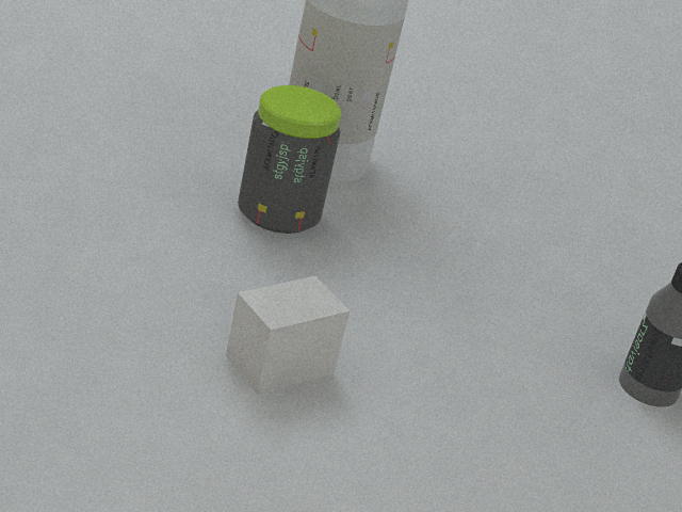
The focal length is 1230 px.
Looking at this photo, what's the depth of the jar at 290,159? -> 99 cm.
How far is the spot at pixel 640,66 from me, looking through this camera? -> 152.4 cm.
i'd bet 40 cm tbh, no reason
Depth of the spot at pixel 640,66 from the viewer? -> 152.4 cm.
